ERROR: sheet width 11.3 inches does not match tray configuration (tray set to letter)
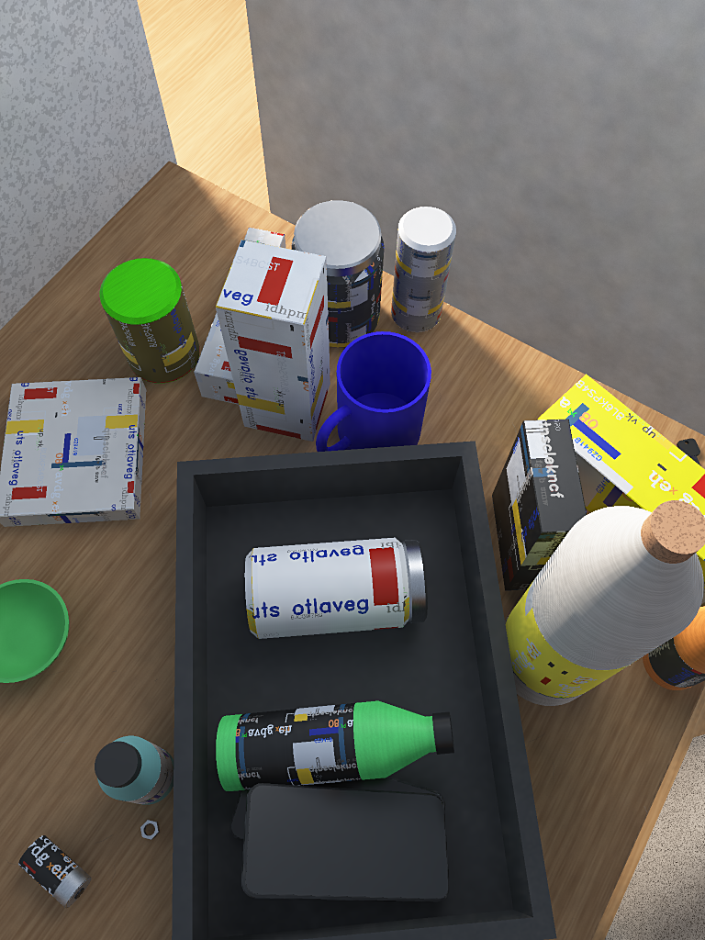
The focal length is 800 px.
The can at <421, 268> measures 2 inches across.
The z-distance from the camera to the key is 30.8 inches.
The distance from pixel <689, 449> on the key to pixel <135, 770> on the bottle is 22.7 inches.
